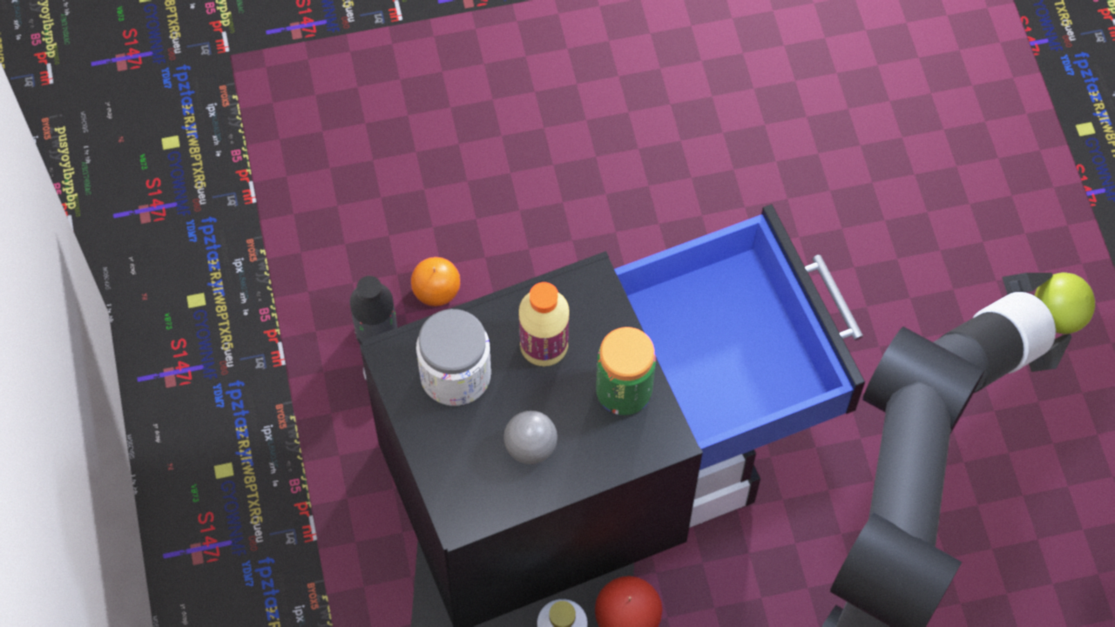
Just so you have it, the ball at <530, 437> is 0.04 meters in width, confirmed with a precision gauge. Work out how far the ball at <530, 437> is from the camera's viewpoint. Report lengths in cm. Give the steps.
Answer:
Actual span = 4.0 cm (from the question)
Edges: (504, 437), (557, 437)
Apparent span = 557 − 504 = 53 px
Focal length ≈ 2100 px
Depth = focal length × actual span / apparent span = 2100 × 4.0 / 53 = 158.5 cm
